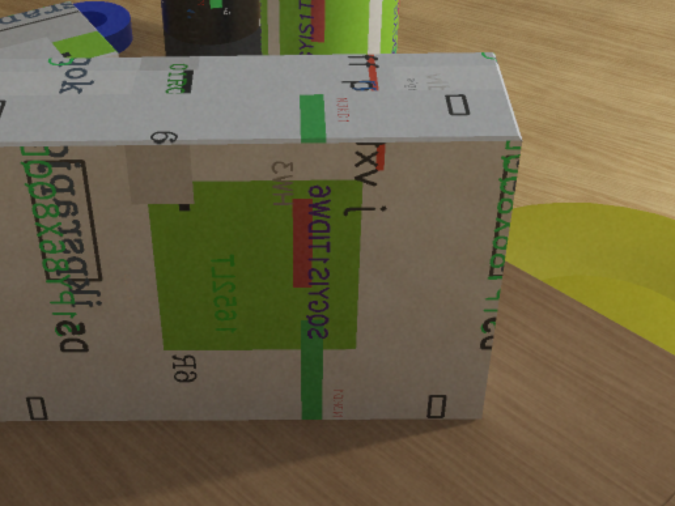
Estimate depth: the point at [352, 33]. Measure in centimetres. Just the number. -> 65.5
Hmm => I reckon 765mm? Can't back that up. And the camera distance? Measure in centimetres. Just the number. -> 65.5
